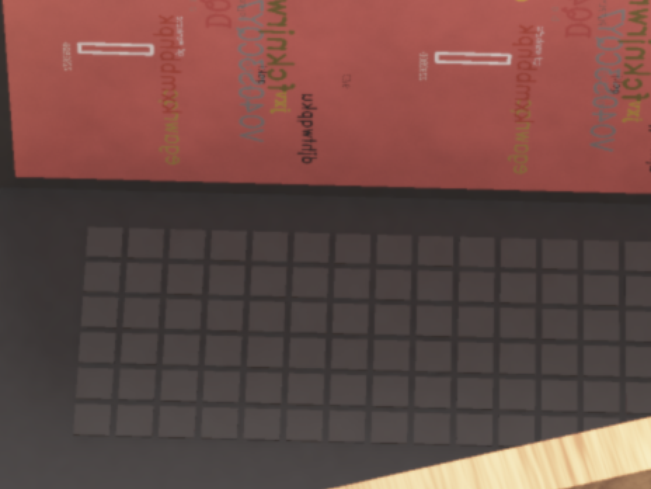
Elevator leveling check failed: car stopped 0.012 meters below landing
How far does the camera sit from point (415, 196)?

2.12 meters

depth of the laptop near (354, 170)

2.1 meters

